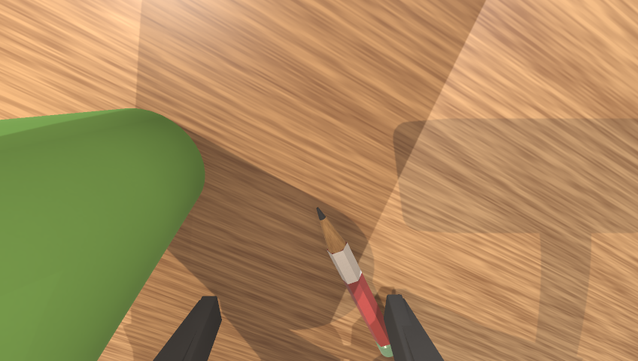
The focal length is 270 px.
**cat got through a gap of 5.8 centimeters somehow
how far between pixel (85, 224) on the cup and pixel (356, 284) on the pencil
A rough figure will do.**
Estimated: 10 centimeters.

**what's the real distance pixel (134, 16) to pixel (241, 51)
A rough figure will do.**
Looks like 4 centimeters.

